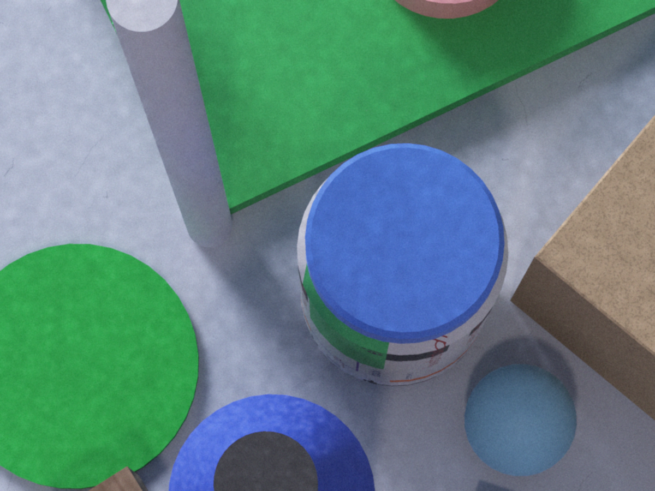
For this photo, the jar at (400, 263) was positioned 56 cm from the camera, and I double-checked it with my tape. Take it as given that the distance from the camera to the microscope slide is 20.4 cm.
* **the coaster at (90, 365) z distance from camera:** 64.9 cm
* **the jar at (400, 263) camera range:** 56 cm
